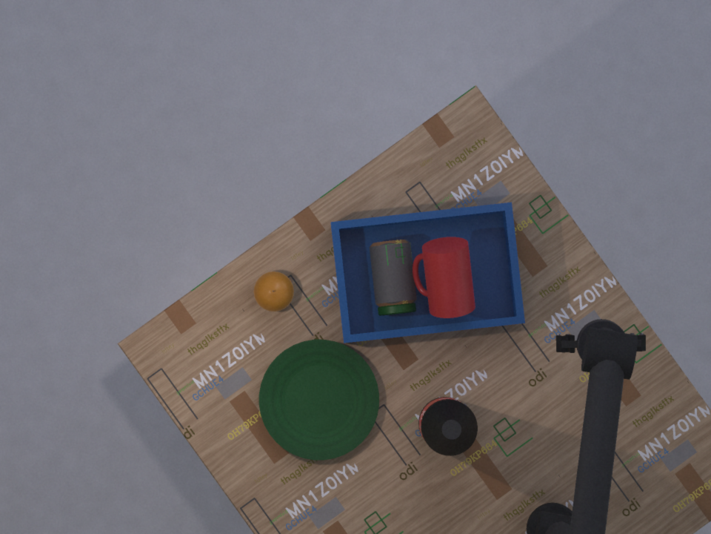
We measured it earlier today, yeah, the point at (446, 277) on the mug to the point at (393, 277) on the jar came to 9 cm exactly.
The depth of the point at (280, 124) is 432 cm.
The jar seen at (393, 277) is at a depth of 360 cm.
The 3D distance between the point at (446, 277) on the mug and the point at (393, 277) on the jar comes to 9 cm.
